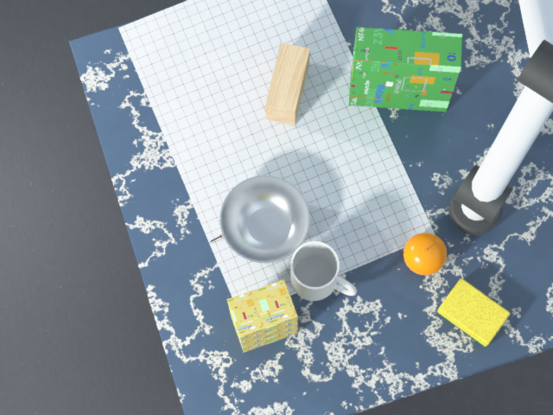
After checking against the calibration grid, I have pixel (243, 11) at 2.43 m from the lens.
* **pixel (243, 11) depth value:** 2.43 m.
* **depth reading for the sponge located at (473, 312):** 2.27 m.
